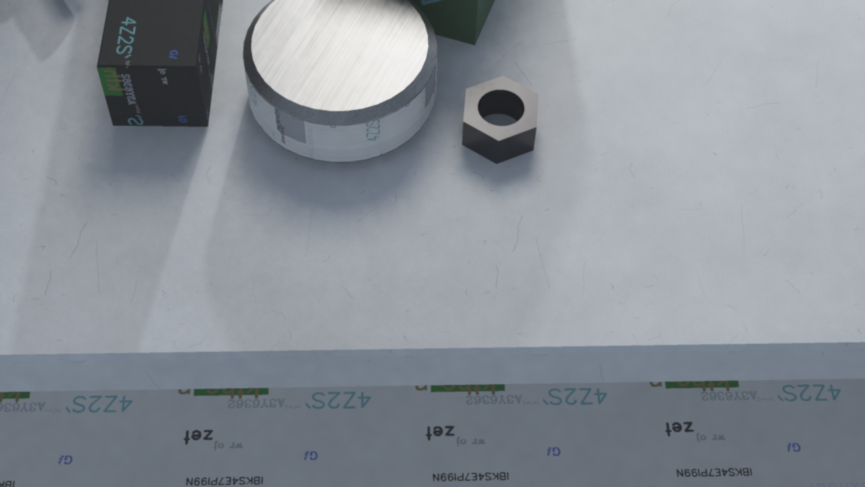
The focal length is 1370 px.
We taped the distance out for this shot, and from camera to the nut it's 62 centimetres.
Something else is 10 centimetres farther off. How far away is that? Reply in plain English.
That comes to 72 centimetres.

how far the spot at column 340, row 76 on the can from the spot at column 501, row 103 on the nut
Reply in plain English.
7.7 centimetres

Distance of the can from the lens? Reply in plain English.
59.1 centimetres.

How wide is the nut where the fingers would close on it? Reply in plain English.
3.2 centimetres wide.

